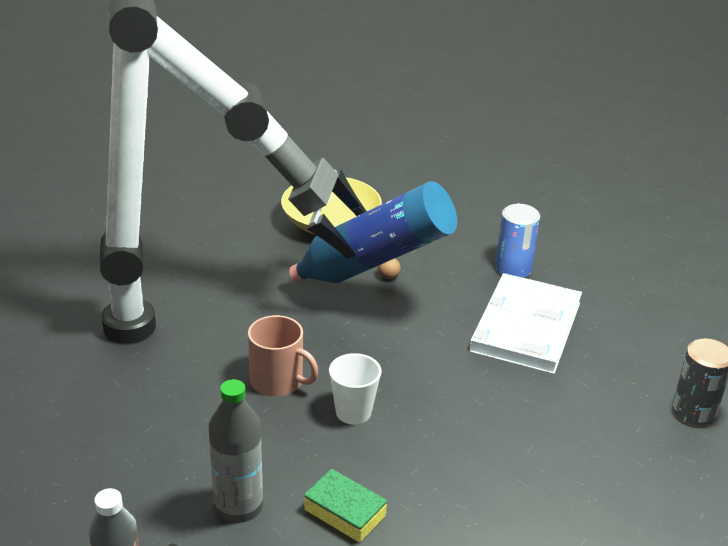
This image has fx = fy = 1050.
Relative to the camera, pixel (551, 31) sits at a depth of 2.84 m.
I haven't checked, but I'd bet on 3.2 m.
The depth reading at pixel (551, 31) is 2.84 m.
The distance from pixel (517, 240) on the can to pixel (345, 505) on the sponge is 0.64 m.
